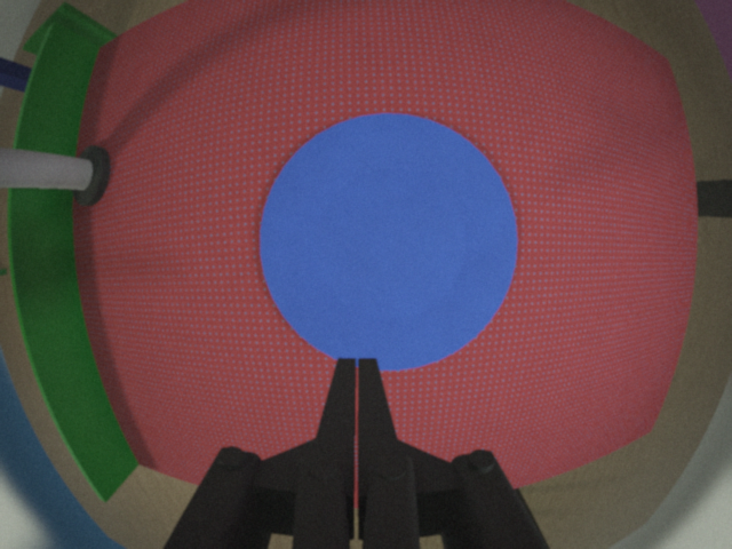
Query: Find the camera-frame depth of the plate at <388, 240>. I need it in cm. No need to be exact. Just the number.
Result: 28
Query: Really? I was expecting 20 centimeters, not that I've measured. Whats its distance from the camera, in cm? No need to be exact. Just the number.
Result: 28
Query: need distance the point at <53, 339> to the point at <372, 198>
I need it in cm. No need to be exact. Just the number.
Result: 52
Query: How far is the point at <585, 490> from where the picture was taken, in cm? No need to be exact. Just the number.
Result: 130
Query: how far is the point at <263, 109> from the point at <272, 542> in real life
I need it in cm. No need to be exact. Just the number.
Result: 252
